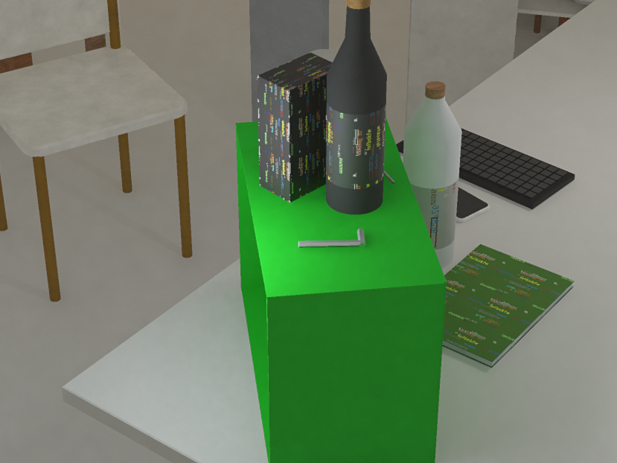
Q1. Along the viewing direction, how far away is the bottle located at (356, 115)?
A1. 1.75m

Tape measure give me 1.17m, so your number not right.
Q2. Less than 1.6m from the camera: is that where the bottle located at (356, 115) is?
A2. yep

